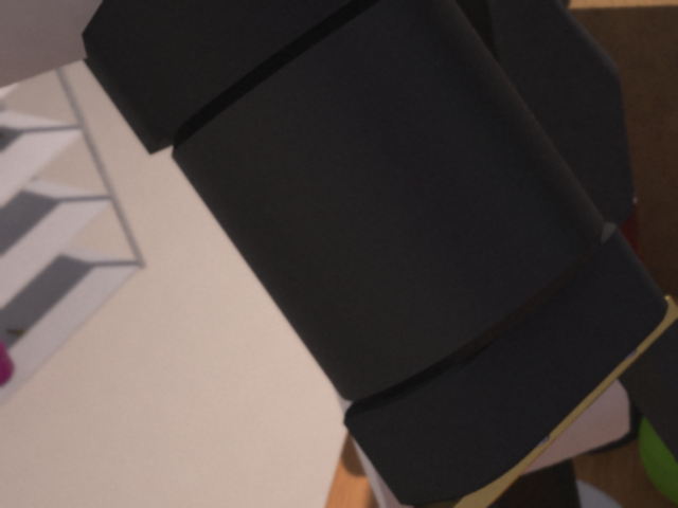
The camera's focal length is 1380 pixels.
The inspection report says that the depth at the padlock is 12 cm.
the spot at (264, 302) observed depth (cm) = 215.3
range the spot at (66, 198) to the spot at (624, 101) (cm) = 155.4
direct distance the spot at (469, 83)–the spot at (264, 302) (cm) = 186.6
